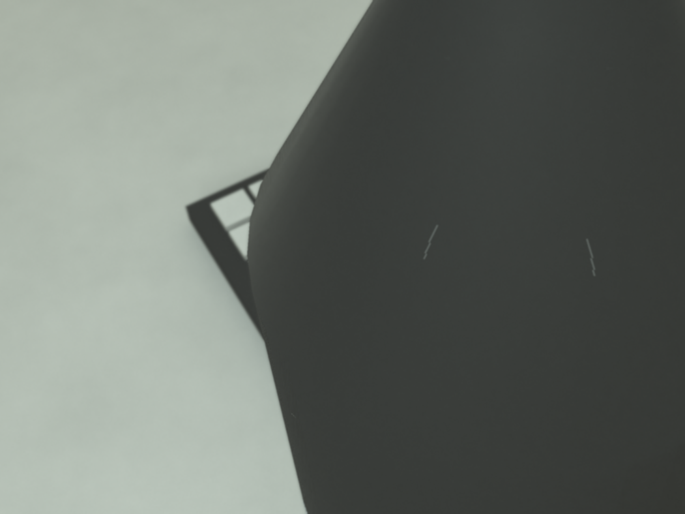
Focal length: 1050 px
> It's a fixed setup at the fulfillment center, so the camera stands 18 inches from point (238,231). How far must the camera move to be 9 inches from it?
9 inches
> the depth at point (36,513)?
15.8 inches
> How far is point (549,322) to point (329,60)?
16.8 inches
